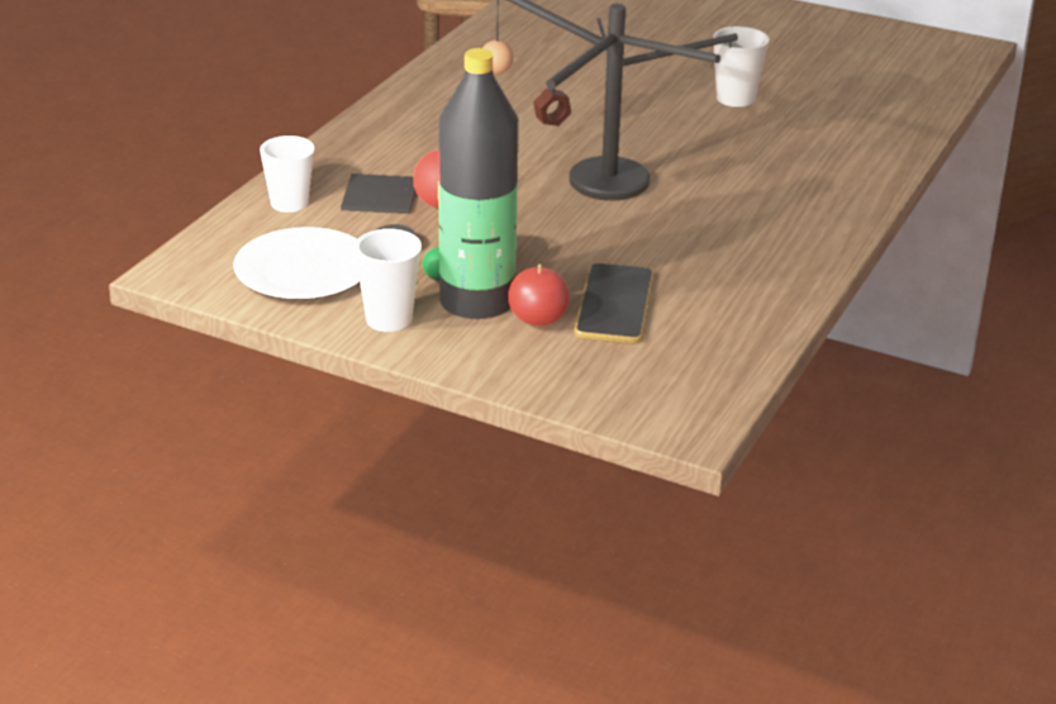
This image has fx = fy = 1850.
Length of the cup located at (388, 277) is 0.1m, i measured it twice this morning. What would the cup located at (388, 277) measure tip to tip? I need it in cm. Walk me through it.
Real span ≈ 10.0 cm (from the question)
No estimate is needed, so the answer is 10.0 cm.
